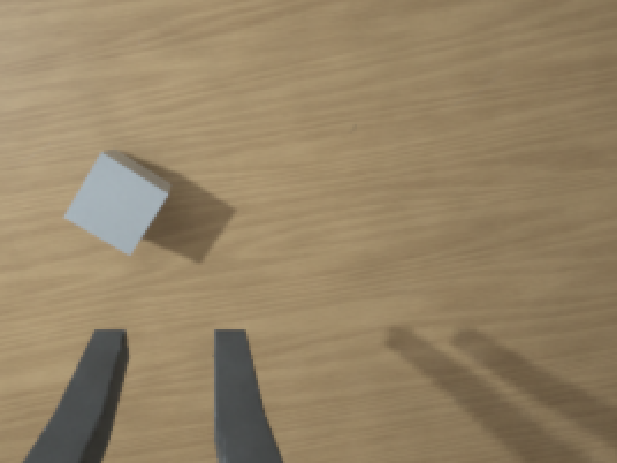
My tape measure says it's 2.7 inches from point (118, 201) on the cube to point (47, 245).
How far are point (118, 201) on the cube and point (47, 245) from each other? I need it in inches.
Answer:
2.7 inches
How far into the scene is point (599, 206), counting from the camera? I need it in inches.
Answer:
about 11.8 inches
